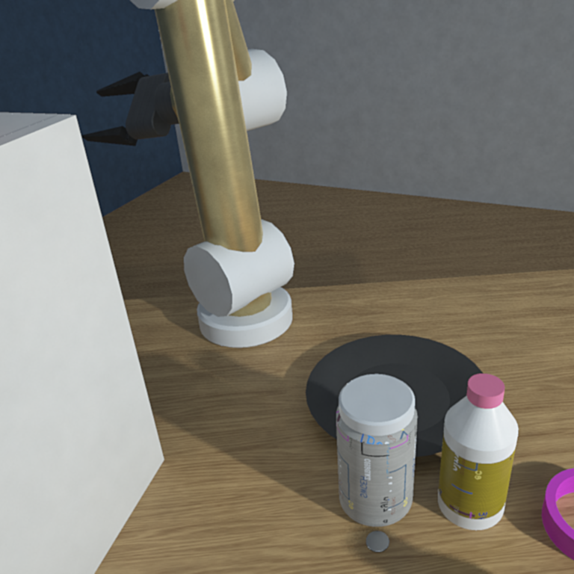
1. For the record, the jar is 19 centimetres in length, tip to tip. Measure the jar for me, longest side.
19 centimetres.
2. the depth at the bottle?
65 centimetres.
